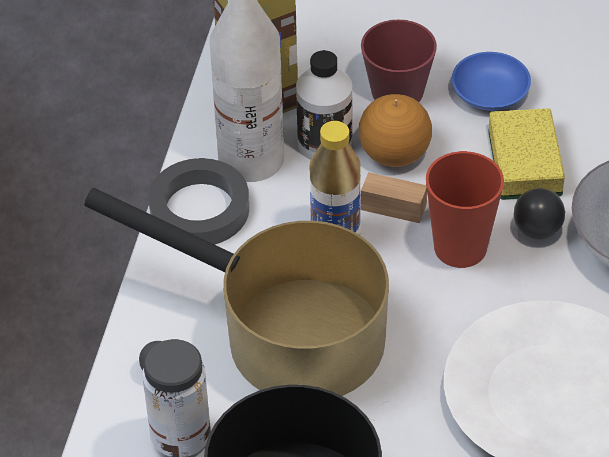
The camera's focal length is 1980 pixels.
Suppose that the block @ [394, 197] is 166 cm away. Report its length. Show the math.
Distance = 166.0 cm (as stated)
Endpoints: (361, 190), (425, 204)
Apparent size = √((425 - 361)² + (204 - 190)²) = 66 px
Actual size = distance × apparent size / focal length = 166.0 × 66 / 1980 = 5.5 cm
